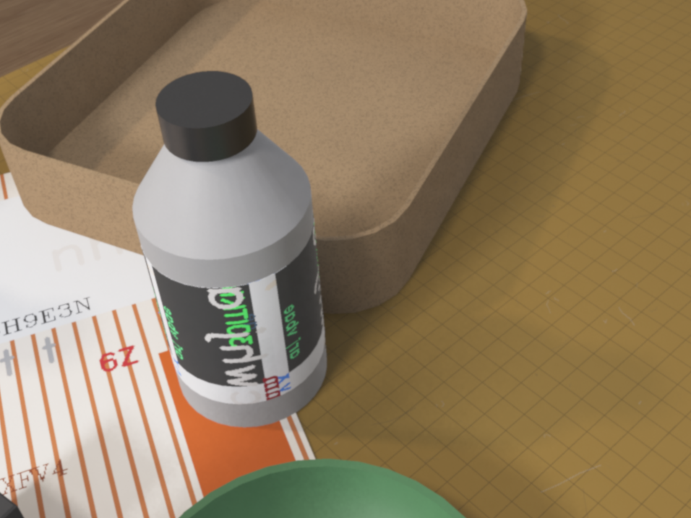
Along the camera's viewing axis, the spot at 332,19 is 56cm out.
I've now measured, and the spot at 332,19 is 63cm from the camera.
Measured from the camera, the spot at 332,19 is 63cm away.
